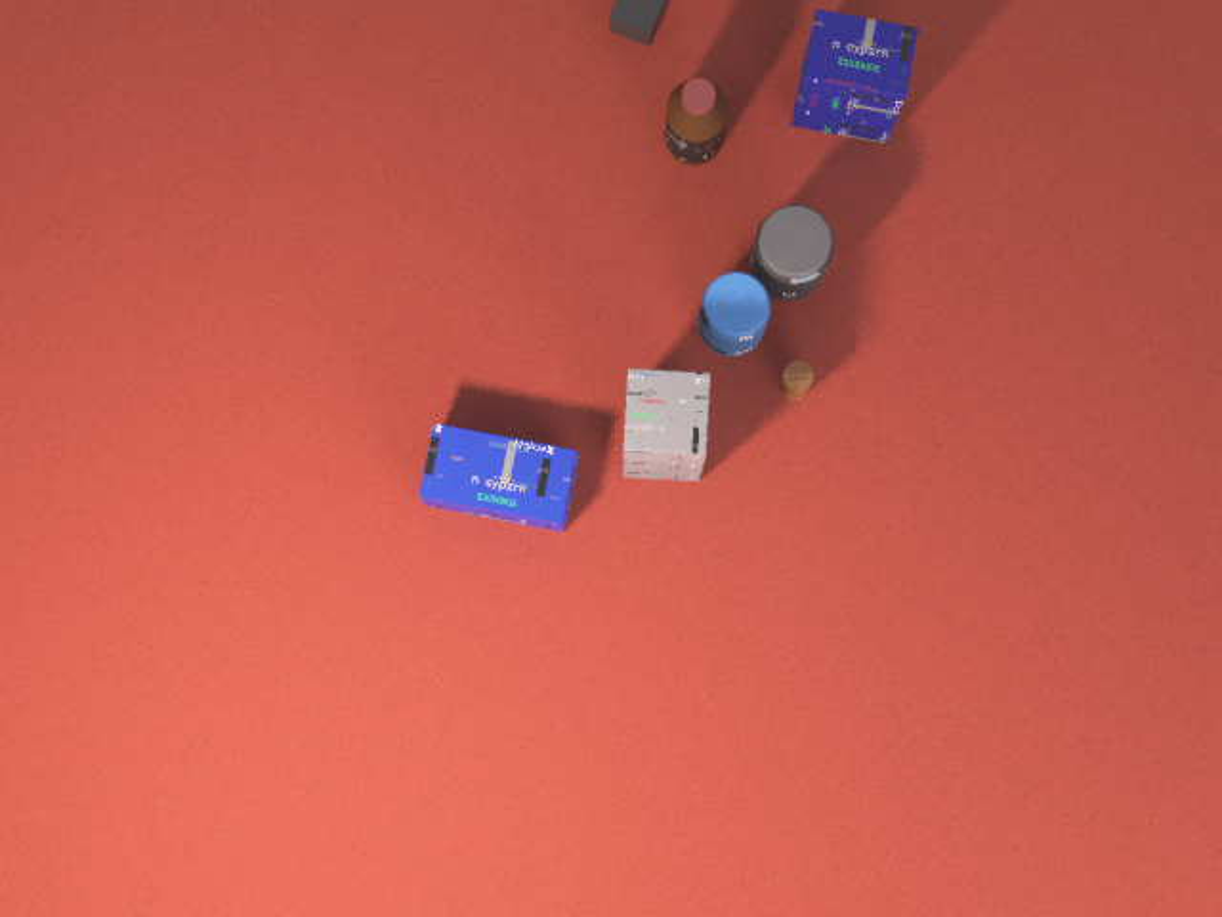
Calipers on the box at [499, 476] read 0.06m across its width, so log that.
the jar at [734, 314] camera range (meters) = 1.86
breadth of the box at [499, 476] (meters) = 0.06
